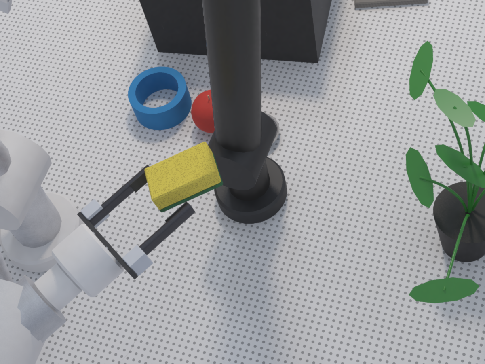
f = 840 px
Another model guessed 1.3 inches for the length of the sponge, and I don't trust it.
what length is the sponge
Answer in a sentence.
Along its longest axis, the sponge measures 3.6 inches.
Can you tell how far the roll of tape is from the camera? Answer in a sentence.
The distance from the camera to the roll of tape is 58.5 inches.
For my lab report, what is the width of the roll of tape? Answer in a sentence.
Width-wise, the roll of tape comes in at 3.9 inches.
